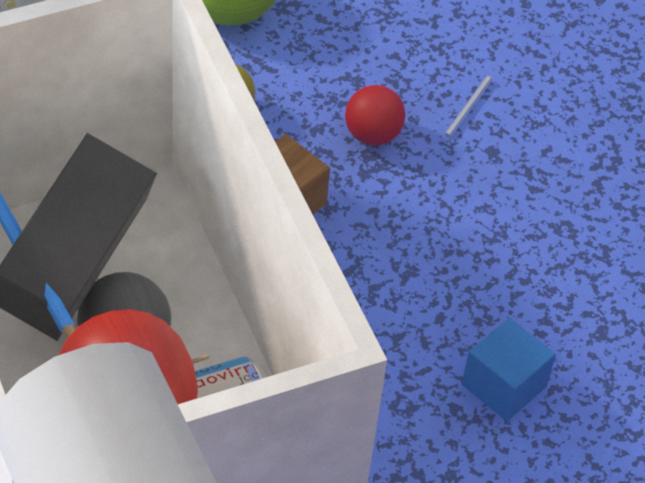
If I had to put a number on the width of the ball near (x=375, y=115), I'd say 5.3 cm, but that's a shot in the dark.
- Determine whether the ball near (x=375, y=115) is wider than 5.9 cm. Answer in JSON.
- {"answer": false}
